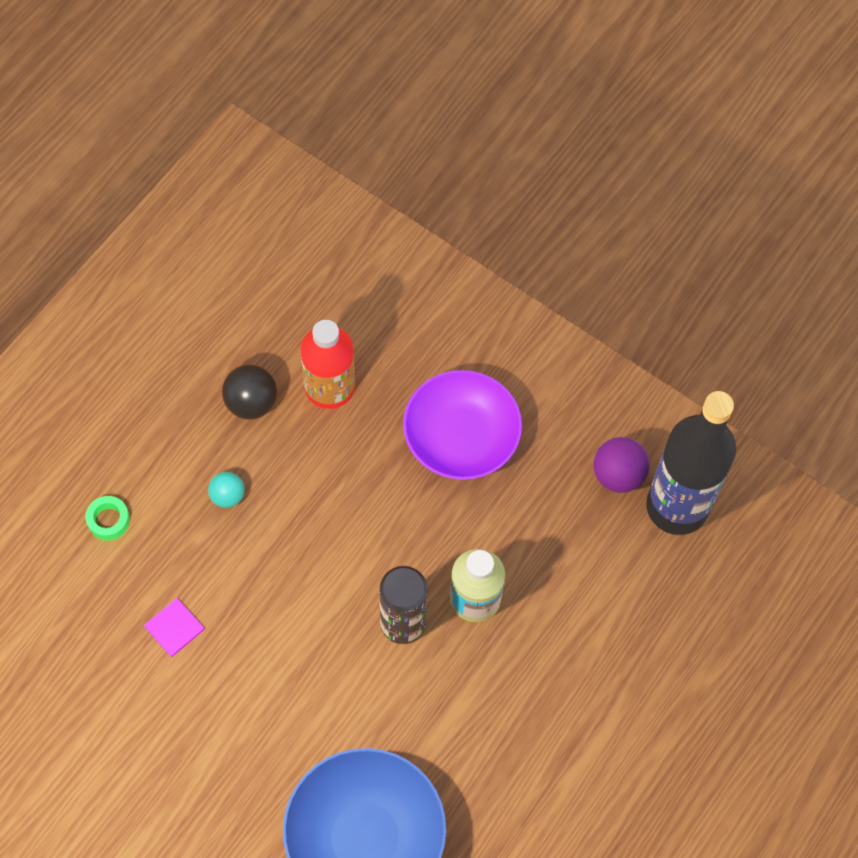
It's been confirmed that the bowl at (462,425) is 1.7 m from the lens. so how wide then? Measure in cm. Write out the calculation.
Distance from the camera ≈ 170.0 cm (from the question)
Edges: (403, 425), (521, 425)
Span in the image = 521 − 403 = 118 px
Focal length ≈ 1820 px
True span = distance from the camera × span in the image ÷ focal length = 170.0 × 118 ÷ 1820 = 11.0 cm
